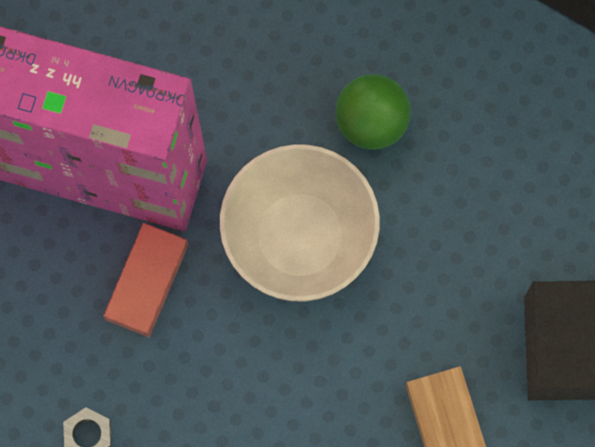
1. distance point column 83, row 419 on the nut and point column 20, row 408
0.05 m
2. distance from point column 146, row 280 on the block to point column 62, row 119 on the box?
0.2 m
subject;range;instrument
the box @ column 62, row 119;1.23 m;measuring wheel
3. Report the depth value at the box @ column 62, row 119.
1.23 m
